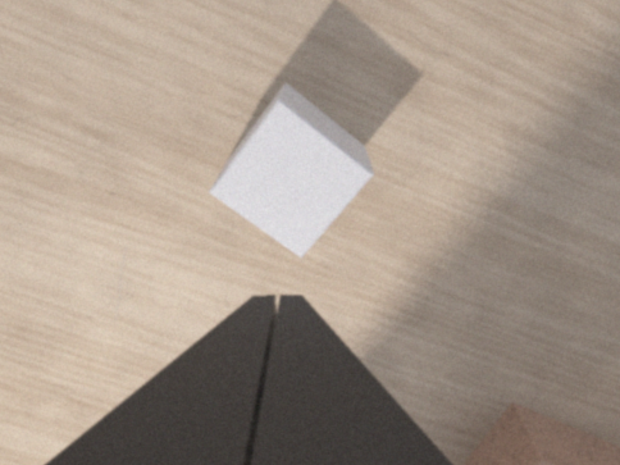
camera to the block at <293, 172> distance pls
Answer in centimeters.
Roughly 21.5 cm.
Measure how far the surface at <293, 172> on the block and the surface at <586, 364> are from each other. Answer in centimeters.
~21.5 cm
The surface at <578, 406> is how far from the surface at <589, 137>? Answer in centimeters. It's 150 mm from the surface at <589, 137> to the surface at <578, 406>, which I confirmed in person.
15 cm
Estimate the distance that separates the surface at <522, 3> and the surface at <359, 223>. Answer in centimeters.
Straight line: 11.3 cm.
